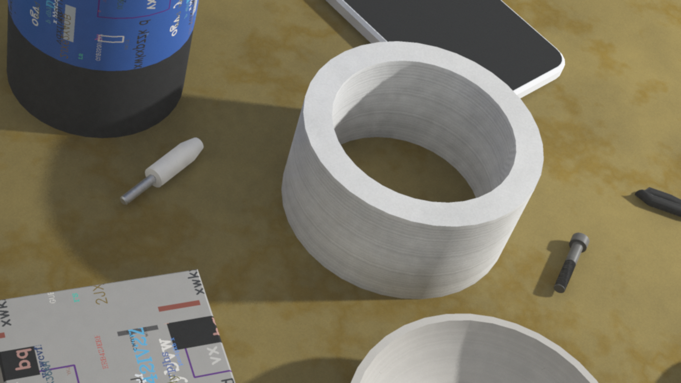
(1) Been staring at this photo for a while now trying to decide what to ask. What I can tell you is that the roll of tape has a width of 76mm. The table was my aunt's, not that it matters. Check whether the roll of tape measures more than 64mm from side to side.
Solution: yes
